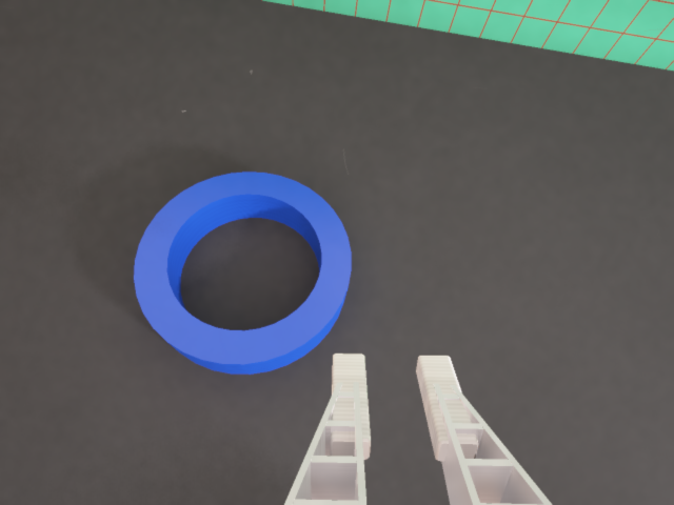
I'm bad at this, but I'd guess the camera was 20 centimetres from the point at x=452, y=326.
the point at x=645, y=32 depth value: 37.4 centimetres
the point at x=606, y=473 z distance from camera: 19 centimetres
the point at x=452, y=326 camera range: 21.8 centimetres
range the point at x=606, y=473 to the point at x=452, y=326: 9.6 centimetres
